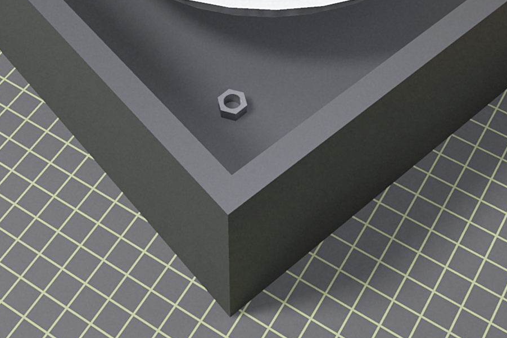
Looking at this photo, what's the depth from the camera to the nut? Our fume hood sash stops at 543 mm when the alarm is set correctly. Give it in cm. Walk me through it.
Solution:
Physical span ≈ 1.0 cm
Edges: (218, 108), (245, 101)
Span in the image = √((245 - 218)² + (108 - 101)²) = 28 px
Focal length ≈ 740 px
Depth = focal length · physical span / span in the image = 740 · 1.0 / 28 = 26.4 cm
